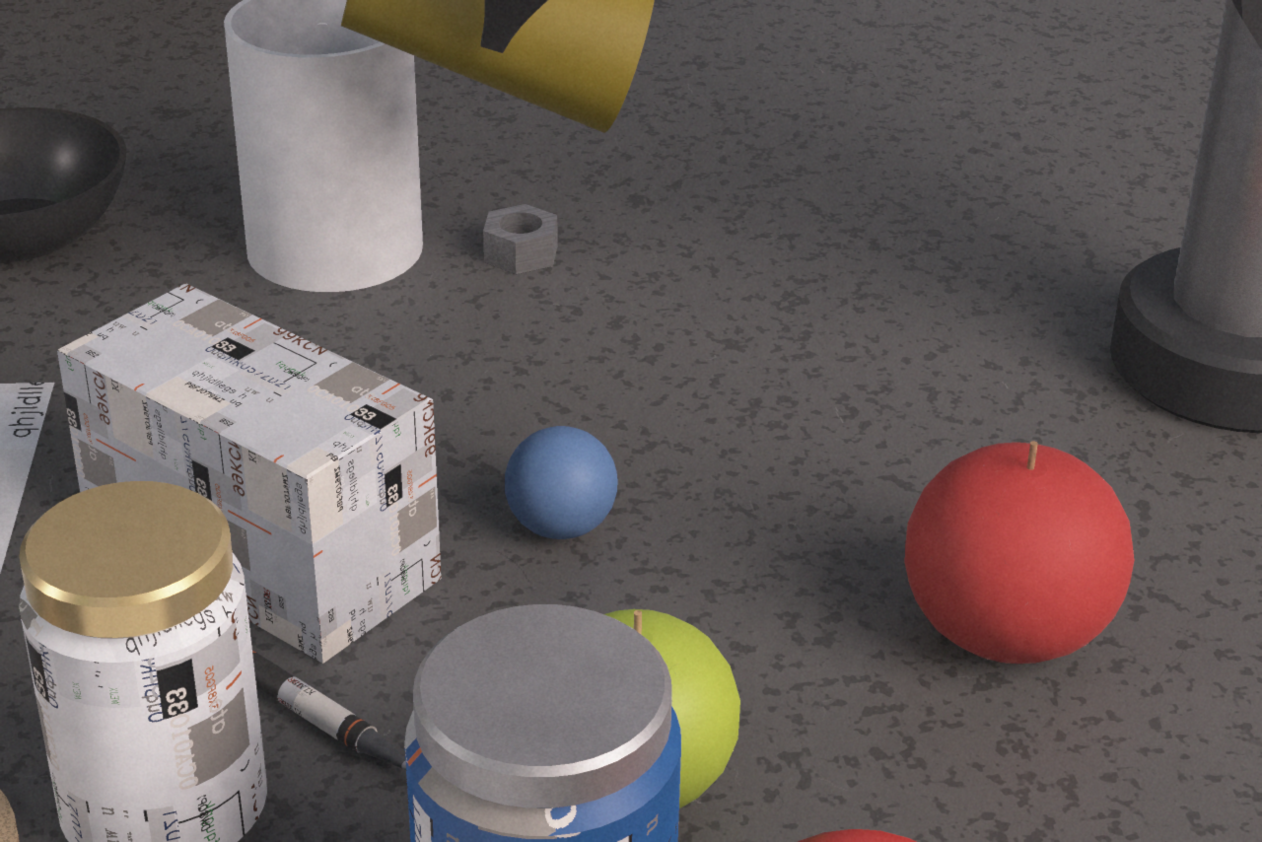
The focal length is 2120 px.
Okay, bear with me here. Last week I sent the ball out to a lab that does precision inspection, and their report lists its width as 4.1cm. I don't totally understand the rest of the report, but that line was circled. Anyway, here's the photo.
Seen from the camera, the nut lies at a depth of 95.4cm.
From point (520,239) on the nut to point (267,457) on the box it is 27.9cm.
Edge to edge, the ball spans 4.1cm.
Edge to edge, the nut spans 3.3cm.
